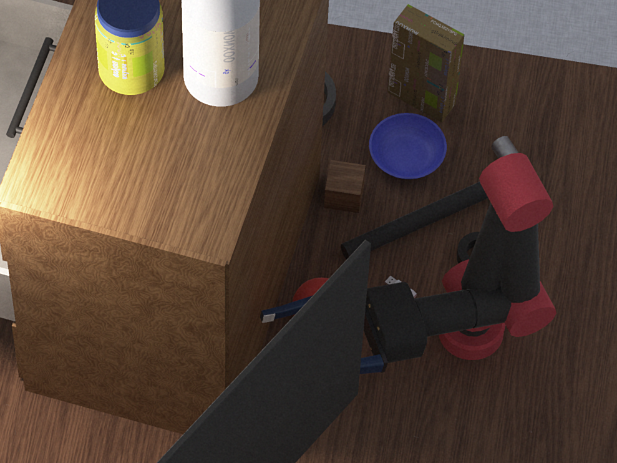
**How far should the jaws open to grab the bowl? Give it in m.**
0.1 m.

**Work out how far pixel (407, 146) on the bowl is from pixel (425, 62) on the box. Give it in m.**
0.13 m.

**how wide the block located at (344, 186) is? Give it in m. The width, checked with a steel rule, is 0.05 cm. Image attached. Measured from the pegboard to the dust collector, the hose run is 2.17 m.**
0.05 cm can't be right. It looks like about 0.05 m.

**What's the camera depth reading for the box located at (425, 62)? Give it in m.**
3.74 m.

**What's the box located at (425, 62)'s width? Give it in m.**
0.1 m.

